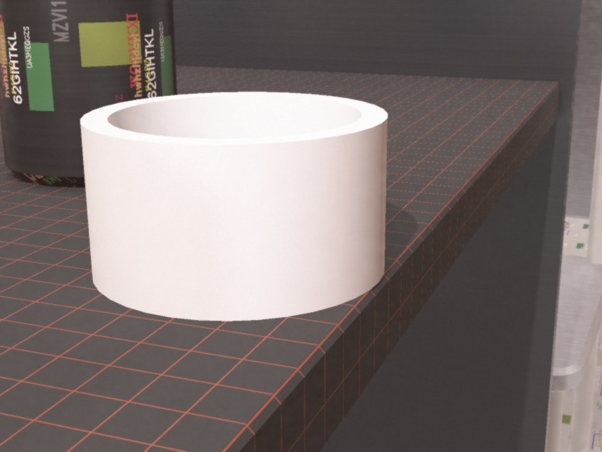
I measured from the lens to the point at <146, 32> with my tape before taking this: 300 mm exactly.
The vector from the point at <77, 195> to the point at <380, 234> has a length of 125 mm.
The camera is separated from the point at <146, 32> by 300 mm.
